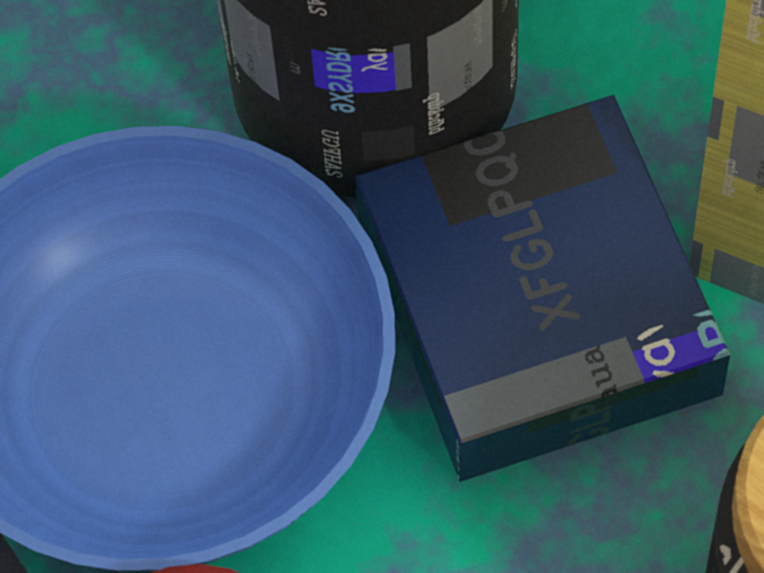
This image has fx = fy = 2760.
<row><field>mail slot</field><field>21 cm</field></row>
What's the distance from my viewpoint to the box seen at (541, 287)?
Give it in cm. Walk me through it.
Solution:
Actual span ≈ 7.7 cm
Edge pixels: (404, 337), (675, 232)
Span in pixels = √((675 - 404)² + (337 - 232)²) = 291 px
Depth = focal length × actual span / span in pixels = 2760 × 7.7 / 291 = 73.0 cm
